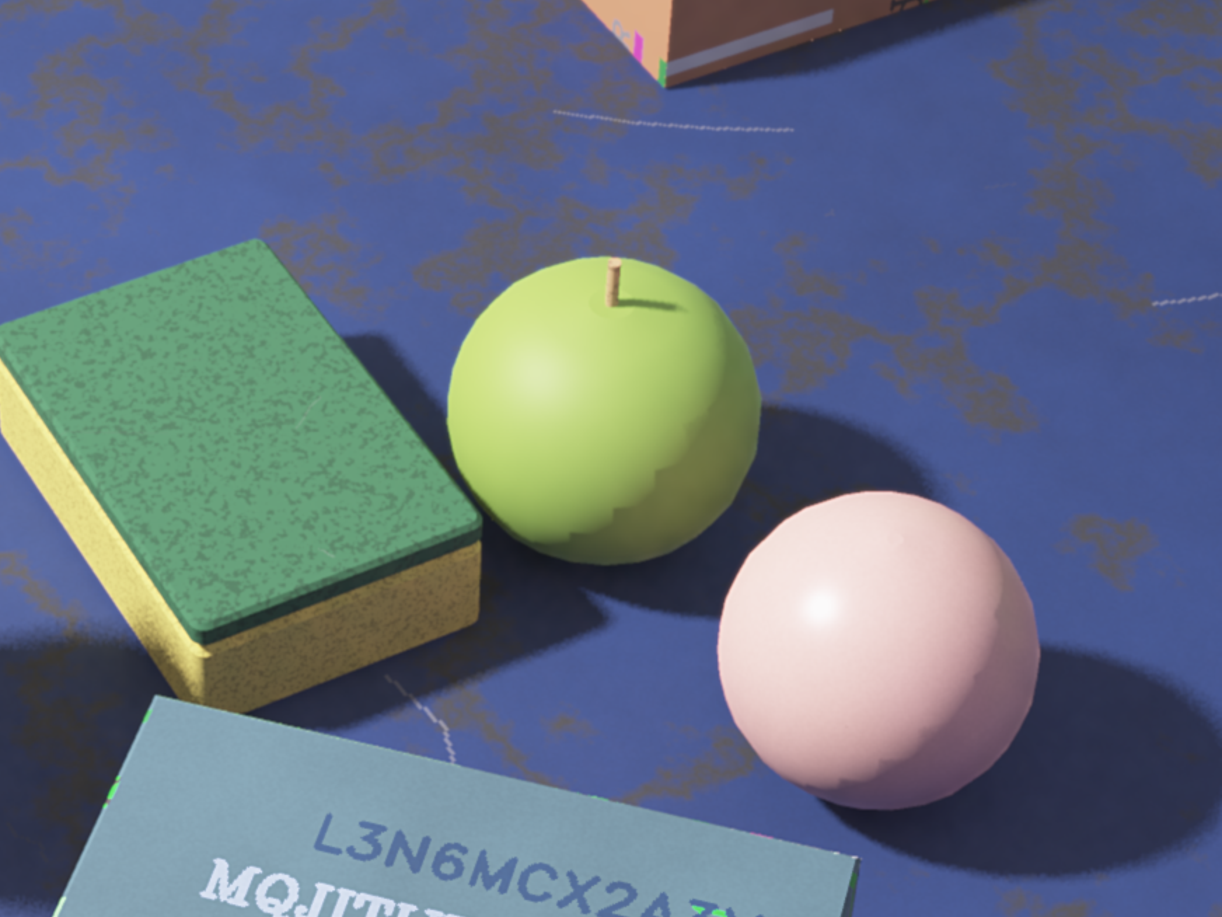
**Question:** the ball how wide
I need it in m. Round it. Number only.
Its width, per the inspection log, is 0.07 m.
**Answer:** 0.07

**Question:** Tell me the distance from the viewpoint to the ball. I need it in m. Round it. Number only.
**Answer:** 0.77

